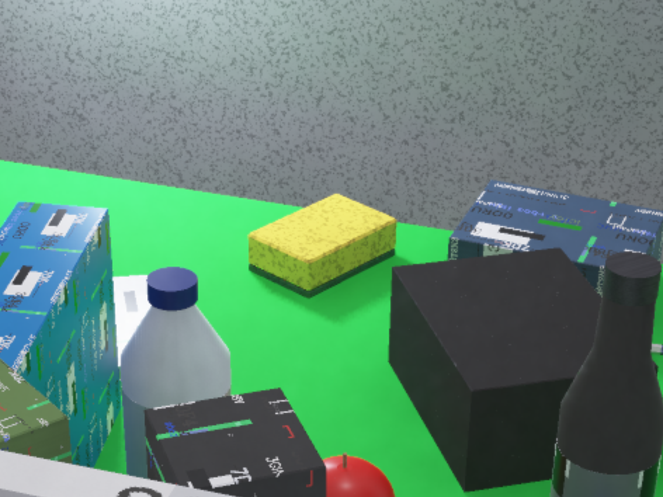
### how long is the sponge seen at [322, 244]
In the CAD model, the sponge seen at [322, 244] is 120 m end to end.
About 118 mm, going by the photo. Is 120 m a typo?

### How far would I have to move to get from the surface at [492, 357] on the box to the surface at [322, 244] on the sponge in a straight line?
It comes to 274 mm.

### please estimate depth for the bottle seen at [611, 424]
Roughly 923 mm from the viewpoint.

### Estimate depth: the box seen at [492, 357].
Maybe 1105 mm.

